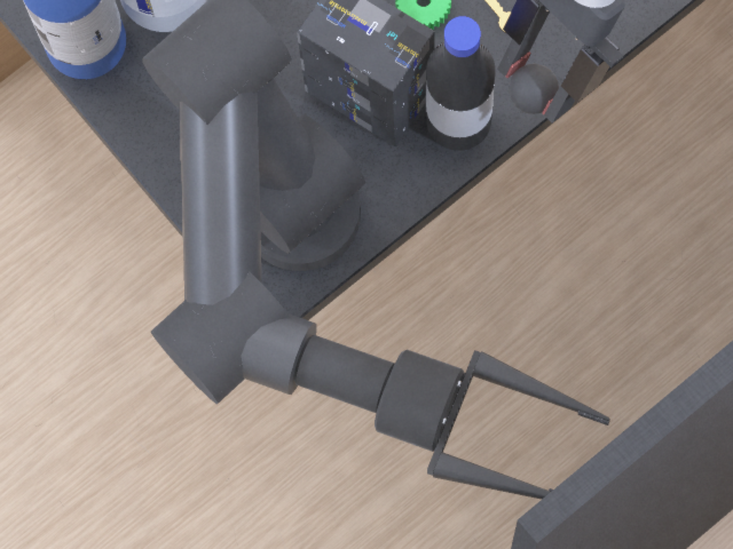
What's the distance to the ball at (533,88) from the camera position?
2.1 metres
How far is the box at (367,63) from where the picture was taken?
2.14 metres
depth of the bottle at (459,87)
2.14 metres
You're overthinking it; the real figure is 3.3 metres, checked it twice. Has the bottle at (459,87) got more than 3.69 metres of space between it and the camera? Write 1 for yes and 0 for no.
0
